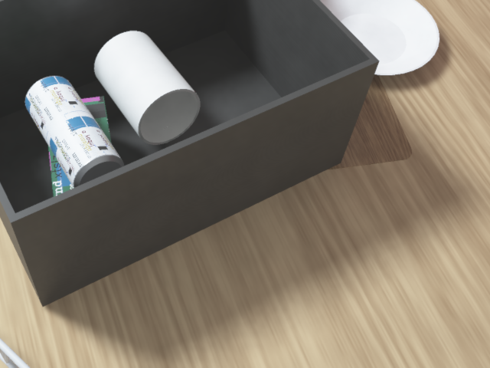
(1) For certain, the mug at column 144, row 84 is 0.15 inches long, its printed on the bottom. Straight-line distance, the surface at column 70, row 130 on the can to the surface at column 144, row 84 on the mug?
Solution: 4.1 inches
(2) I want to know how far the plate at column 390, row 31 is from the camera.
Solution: 35.6 inches
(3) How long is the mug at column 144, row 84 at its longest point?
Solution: That 0.15 inches doesn't fit this picture. I'd estimate 5.1 inches.
